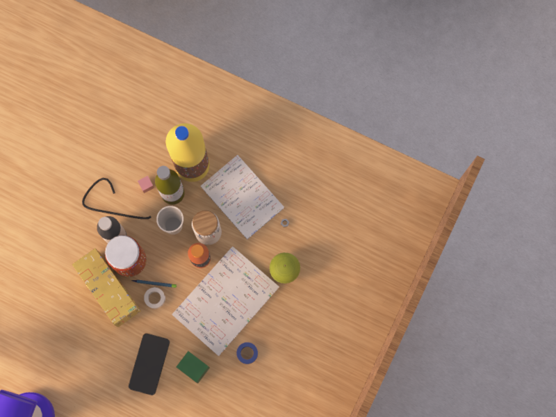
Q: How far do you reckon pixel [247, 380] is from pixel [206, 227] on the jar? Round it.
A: 0.4 m
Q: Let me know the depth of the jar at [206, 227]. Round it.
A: 2.5 m
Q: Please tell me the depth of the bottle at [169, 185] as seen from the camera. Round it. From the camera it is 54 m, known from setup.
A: Roughly 2.5 m. The 54 m figure must have the wrong number or unit.
